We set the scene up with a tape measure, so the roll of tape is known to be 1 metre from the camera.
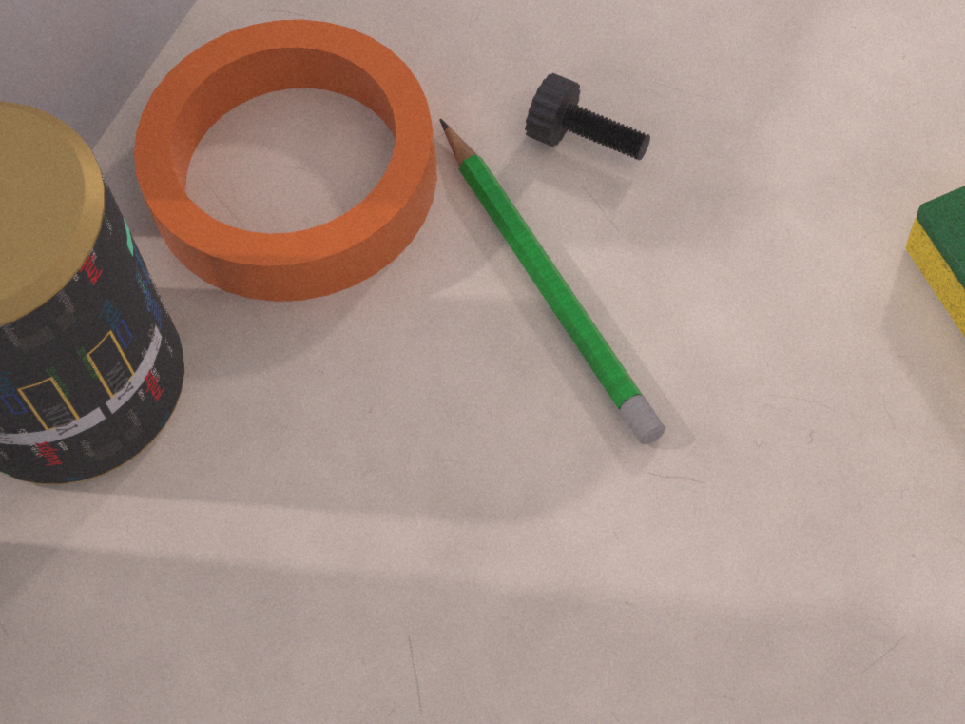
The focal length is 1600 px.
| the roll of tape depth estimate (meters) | 1 |
